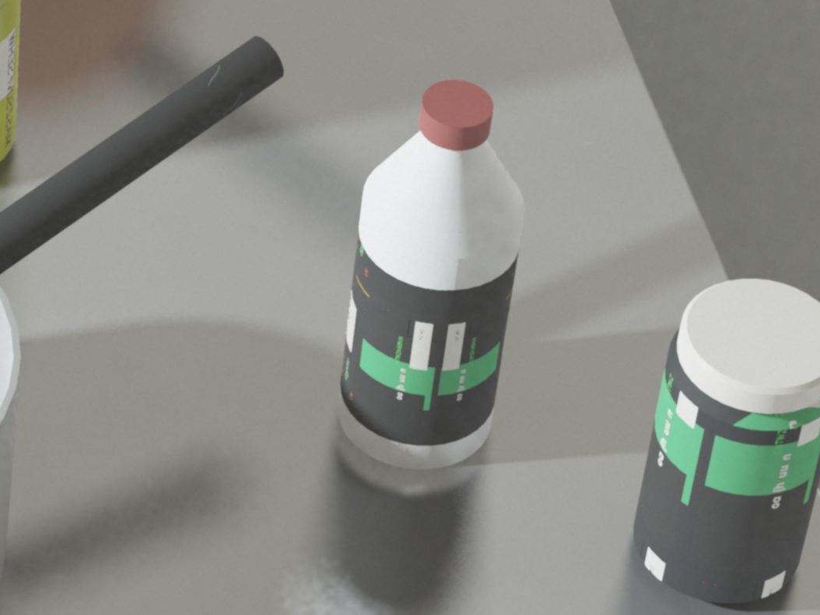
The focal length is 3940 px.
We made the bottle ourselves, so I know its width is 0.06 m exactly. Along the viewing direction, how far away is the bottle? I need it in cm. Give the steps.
Actual size = 6.0 cm (given)
Endpoints: (354, 263), (512, 285)
Size in the image = sqrt((512 - 354)^2 + (285 - 263)^2) = 160 px
Depth = focal length * actual size / size in the image = 3940 * 6.0 / 160 = 147.8 cm
